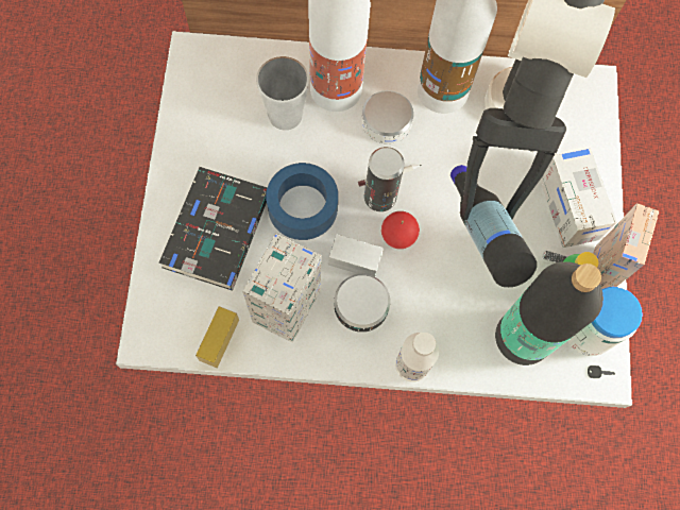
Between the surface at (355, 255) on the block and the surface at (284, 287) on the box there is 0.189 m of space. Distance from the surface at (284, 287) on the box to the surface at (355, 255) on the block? 0.189 m
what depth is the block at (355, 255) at 1.218 m
